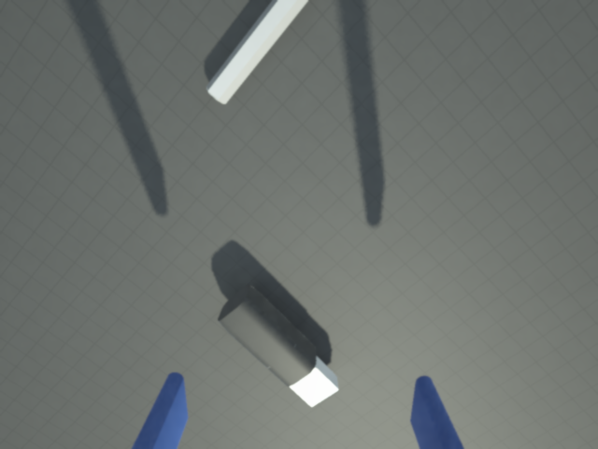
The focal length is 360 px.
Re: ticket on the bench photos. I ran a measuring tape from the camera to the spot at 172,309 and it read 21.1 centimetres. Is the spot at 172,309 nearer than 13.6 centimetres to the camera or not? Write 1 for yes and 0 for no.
0

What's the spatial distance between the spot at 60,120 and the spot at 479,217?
21.5 centimetres

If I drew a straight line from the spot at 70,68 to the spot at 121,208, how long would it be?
6.9 centimetres

